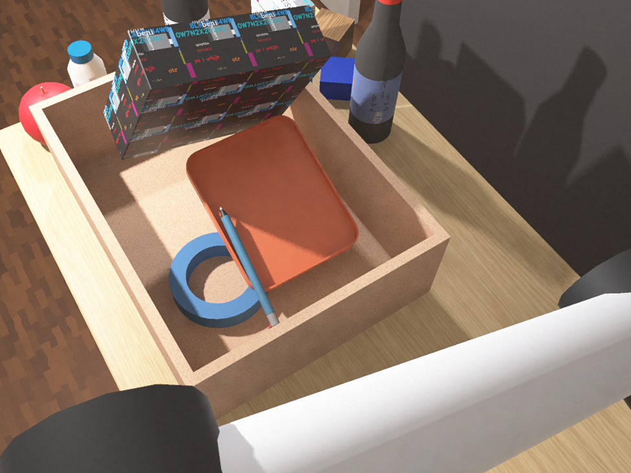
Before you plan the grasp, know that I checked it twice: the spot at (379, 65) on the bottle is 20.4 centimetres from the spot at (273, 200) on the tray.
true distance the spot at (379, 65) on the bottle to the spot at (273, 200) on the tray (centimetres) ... 20.4
